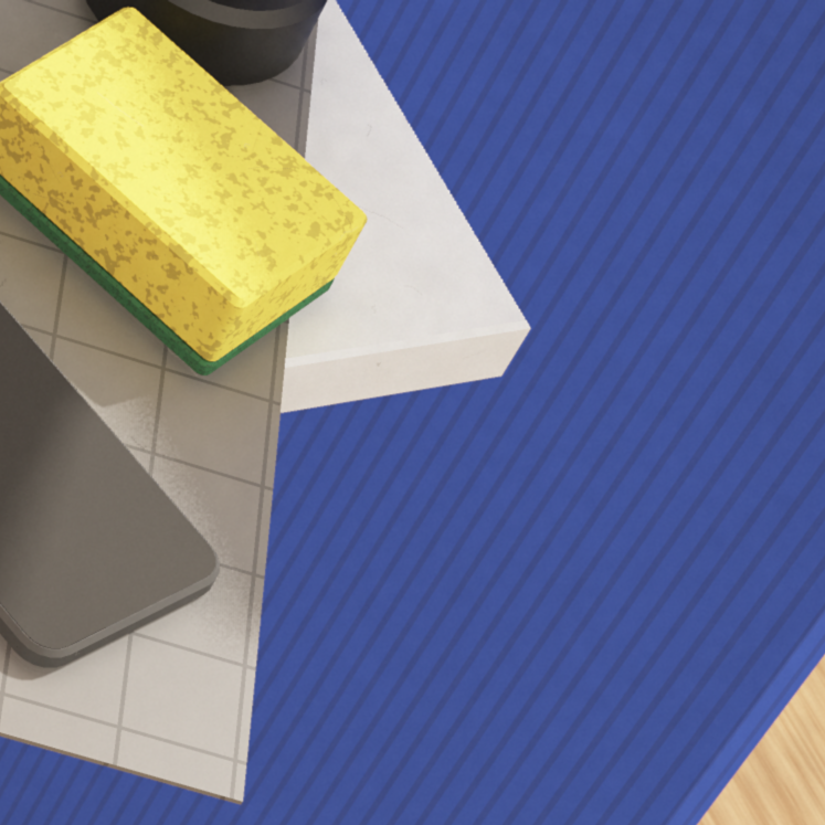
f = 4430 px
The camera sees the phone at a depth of 128 cm.
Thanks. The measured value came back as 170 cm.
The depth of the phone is 170 cm.
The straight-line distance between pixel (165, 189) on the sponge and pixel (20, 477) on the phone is 15 cm.
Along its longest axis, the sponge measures 15 cm.
